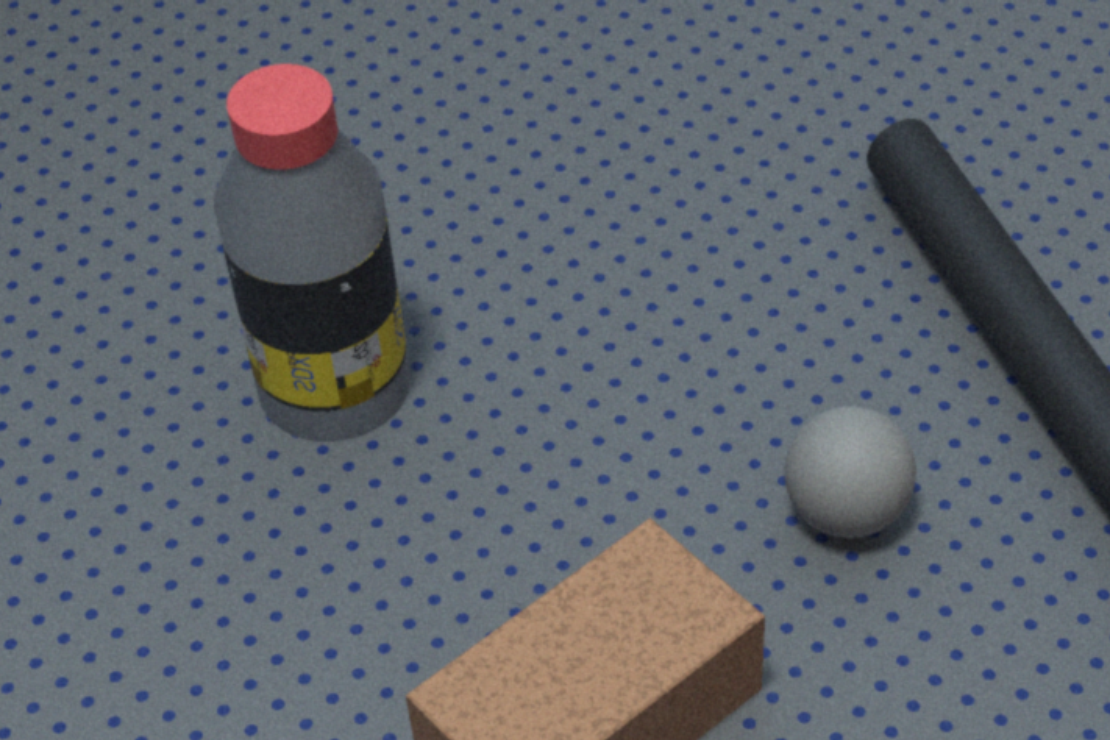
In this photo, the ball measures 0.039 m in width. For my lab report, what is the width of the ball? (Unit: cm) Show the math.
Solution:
Physical size ≈ 3.9 cm (as stated)
Answer: 3.9 cm
